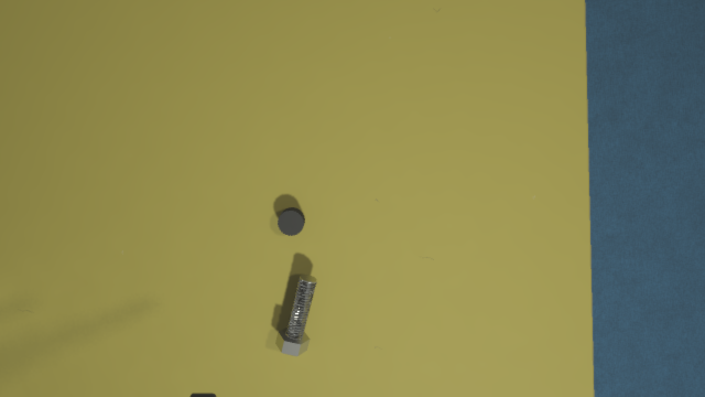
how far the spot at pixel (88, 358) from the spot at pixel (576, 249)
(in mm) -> 452
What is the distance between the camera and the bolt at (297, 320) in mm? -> 387
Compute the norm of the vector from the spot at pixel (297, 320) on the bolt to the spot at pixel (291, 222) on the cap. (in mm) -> 85
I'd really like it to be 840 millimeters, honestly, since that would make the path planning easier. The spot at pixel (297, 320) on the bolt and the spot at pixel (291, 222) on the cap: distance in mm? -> 85
